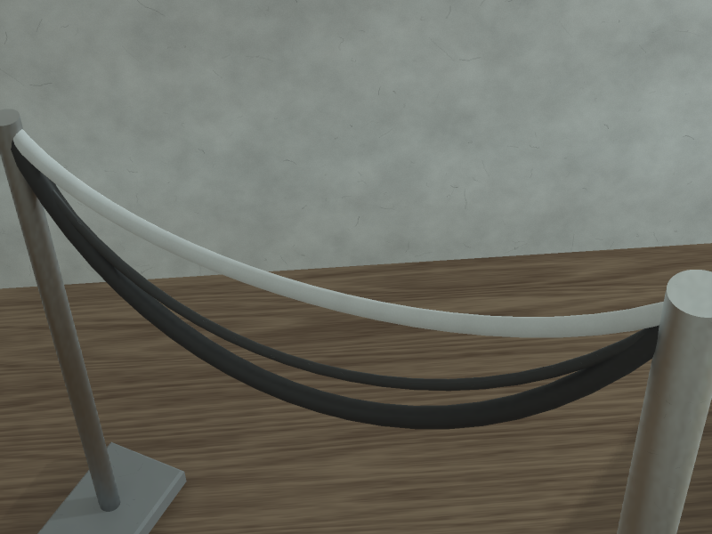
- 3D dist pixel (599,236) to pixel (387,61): 0.31 metres
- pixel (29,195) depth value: 0.63 metres
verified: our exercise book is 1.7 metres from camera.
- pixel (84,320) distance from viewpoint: 0.97 metres
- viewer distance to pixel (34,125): 1.1 metres
